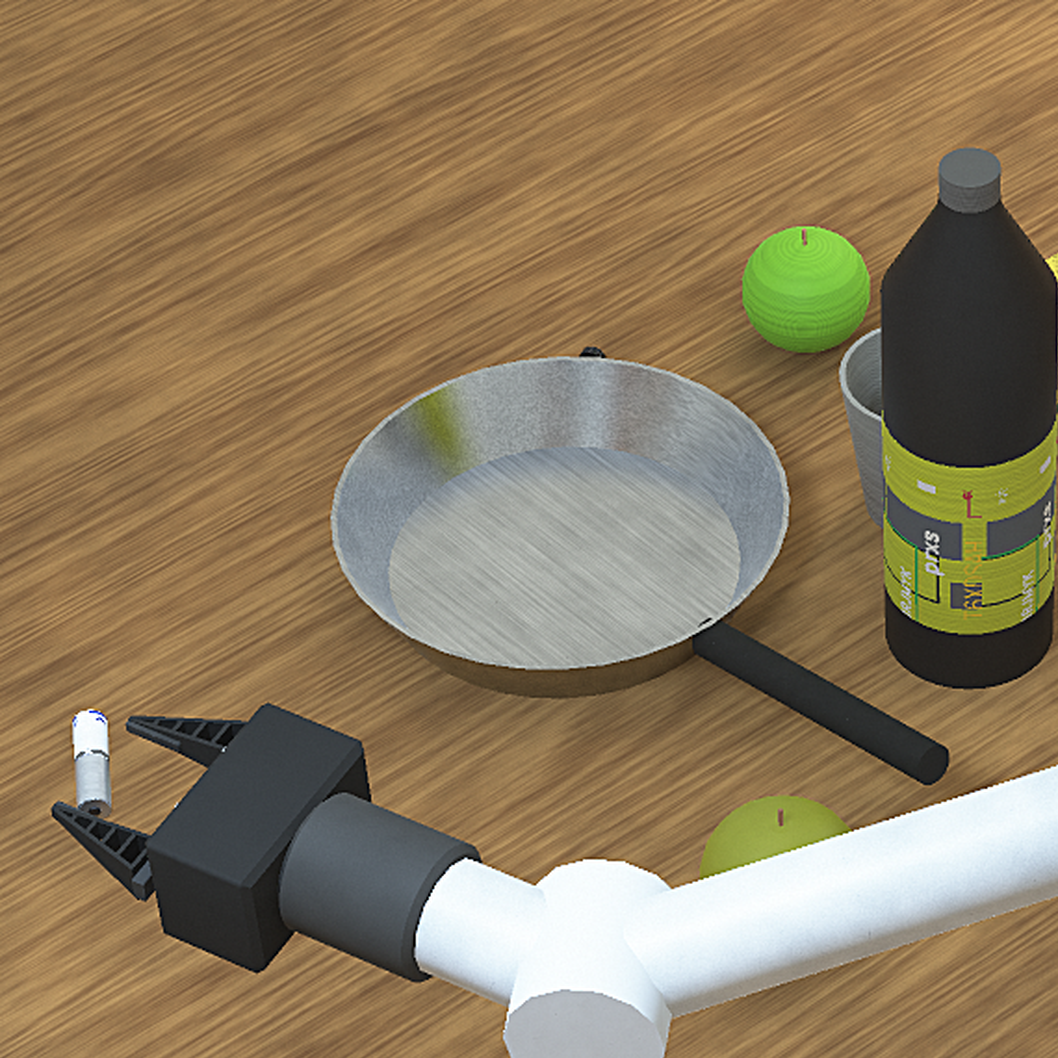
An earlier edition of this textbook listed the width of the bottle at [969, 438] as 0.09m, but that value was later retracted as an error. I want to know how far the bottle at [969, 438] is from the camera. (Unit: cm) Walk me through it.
Real span ~ 8.7 cm
Edges: (882, 418), (1057, 418)
Apparent span = 1057 - 882 = 175 px
Focal length ~ 5310 px
Depth = focal length * real span / apparent span = 5310 * 8.7 / 175 = 264.0 cm
